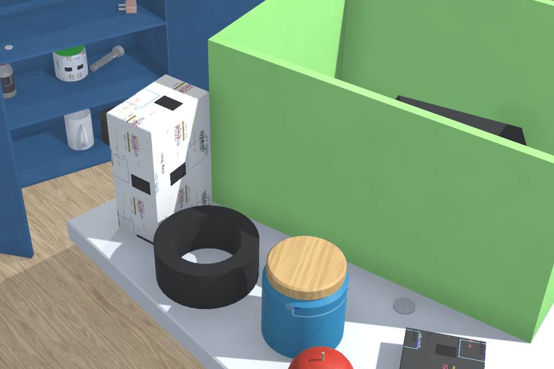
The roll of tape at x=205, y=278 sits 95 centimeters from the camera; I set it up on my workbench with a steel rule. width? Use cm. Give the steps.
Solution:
Distance from the camera = 95.0 cm (given)
Edges: (154, 257), (258, 257)
Size in pixels = 258 − 154 = 104 px
Focal length ≈ 910 px
Real size = distance from the camera × size in pixels ÷ focal length = 95.0 × 104 ÷ 910 = 10.9 cm
